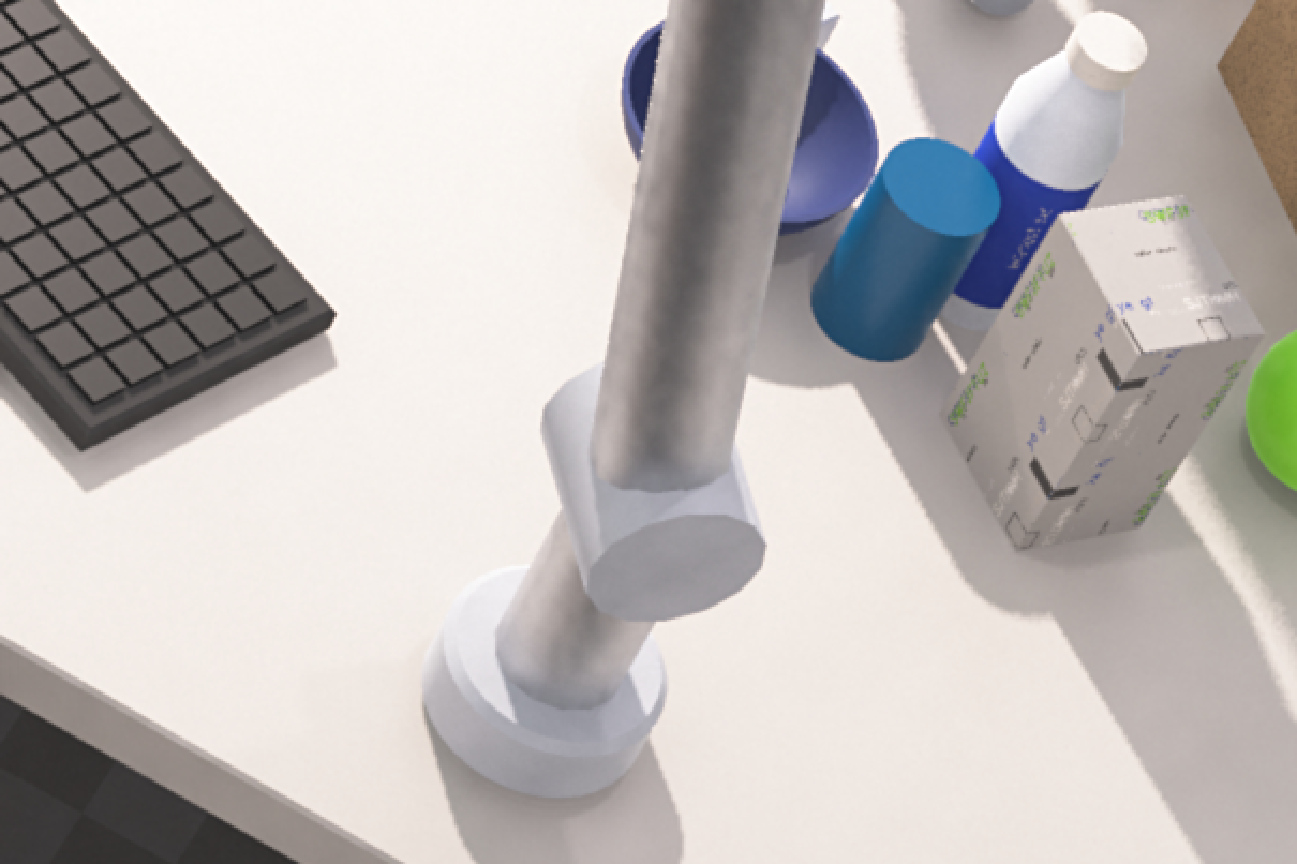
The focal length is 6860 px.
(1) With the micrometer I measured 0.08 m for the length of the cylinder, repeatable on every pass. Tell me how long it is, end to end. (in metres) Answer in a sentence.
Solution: The true length of the cylinder, not its pixel size, is 0.08 m.
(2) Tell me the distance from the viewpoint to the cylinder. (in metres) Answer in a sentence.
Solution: The camera is separated from the cylinder by 2.3 m.
